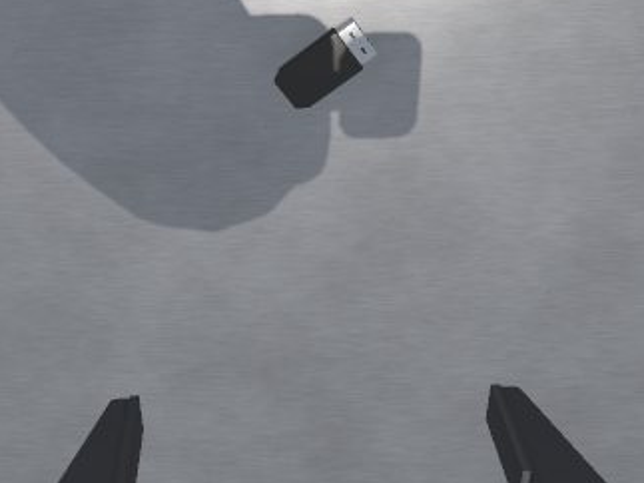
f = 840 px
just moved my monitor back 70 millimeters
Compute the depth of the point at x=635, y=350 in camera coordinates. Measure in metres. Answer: 0.534
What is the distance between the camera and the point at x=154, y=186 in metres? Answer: 0.455
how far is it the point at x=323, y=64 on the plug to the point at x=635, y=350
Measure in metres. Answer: 0.273
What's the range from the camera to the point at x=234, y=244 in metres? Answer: 0.478
